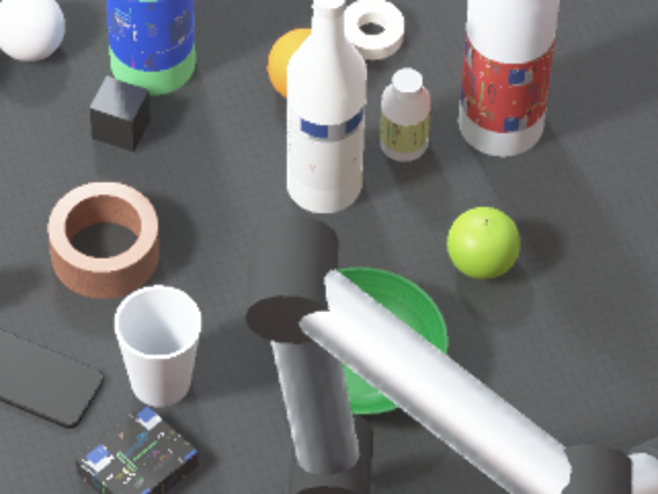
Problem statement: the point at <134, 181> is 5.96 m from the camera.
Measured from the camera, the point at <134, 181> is 5.96 m away.
